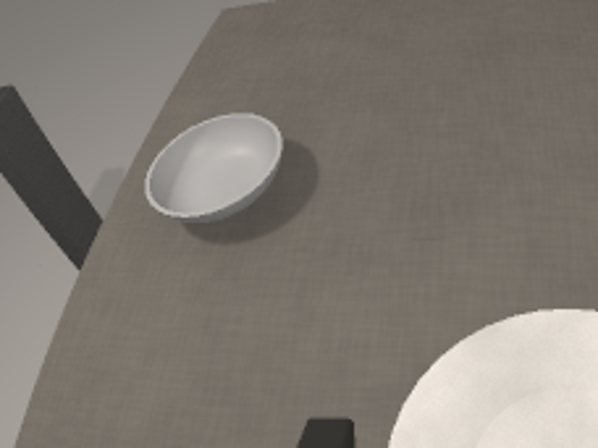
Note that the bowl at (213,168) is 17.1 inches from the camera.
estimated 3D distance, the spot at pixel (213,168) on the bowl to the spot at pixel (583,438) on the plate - 12.3 inches
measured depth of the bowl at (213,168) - 17.1 inches
